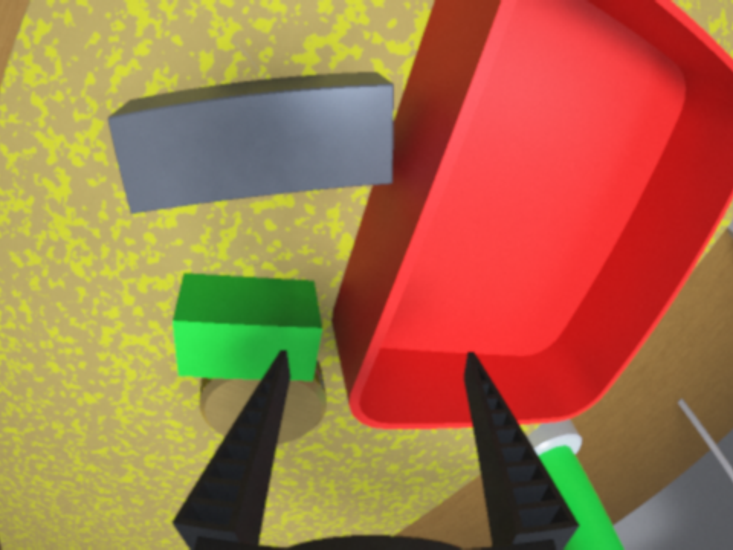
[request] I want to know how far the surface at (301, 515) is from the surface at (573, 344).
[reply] 13.5 in
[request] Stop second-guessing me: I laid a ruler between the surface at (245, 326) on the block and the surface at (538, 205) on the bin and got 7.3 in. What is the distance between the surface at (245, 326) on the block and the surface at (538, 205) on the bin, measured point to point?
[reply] 7.3 in
